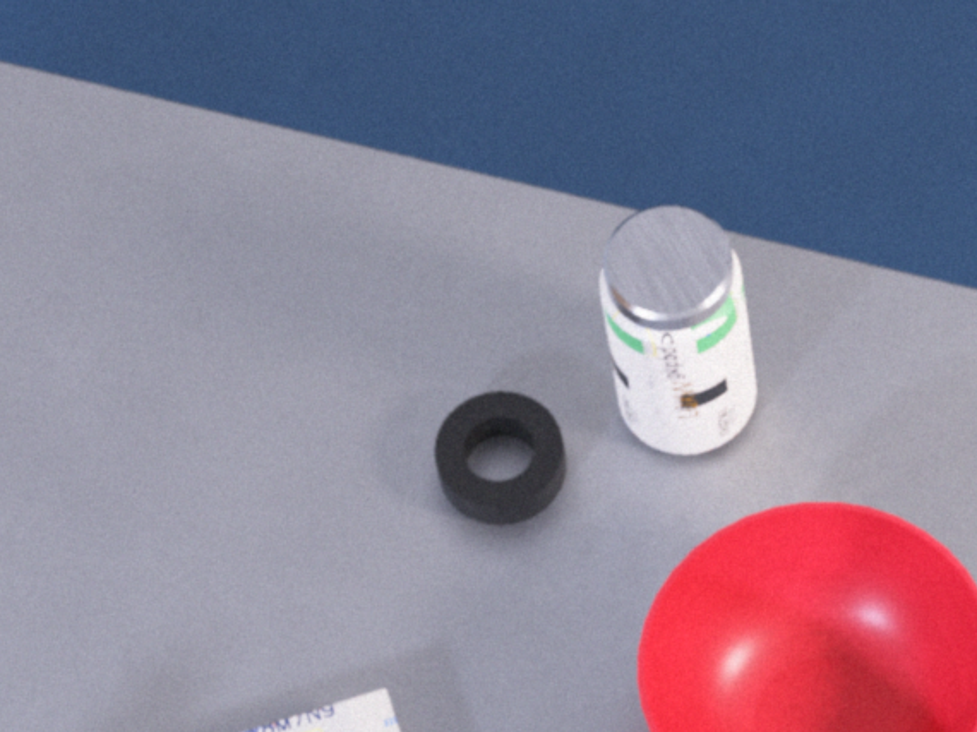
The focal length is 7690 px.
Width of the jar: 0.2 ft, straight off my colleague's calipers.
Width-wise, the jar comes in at 0.2 ft.
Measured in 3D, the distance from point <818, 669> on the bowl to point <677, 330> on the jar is 0.6 ft.
